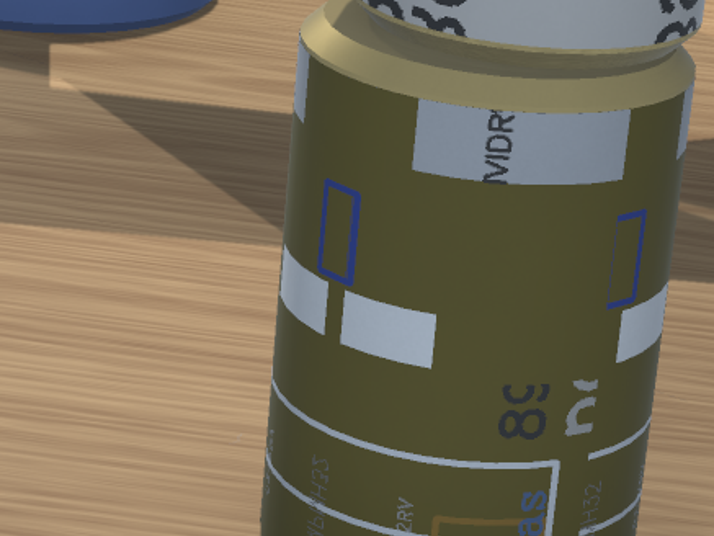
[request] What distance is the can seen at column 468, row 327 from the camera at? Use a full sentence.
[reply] The distance from the camera to the can seen at column 468, row 327 is 539 mm.
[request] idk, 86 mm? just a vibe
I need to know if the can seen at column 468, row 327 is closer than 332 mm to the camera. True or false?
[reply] false
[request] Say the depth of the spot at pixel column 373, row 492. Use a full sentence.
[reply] Seen from the camera, the spot at pixel column 373, row 492 lies at a depth of 554 mm.
